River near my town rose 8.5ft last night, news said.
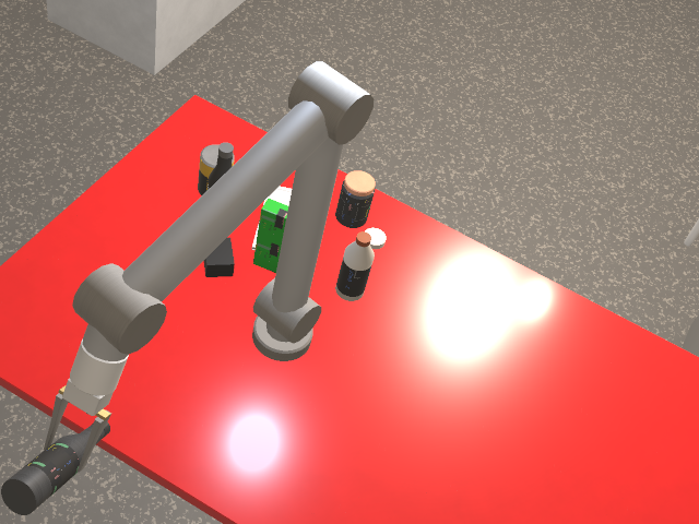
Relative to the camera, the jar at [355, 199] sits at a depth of 7.2ft.
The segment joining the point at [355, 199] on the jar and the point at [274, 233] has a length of 0.7ft.
